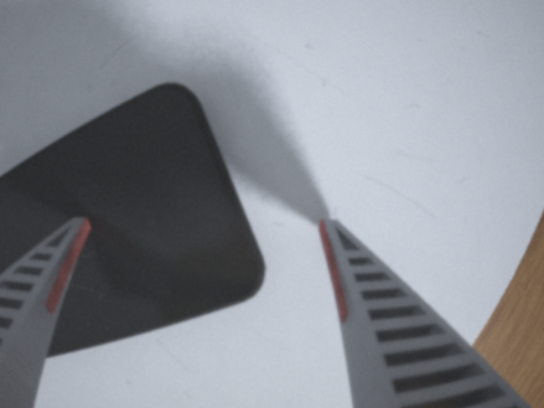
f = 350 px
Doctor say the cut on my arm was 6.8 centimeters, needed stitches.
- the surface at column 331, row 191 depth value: 10.7 centimeters
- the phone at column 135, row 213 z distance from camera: 10 centimeters
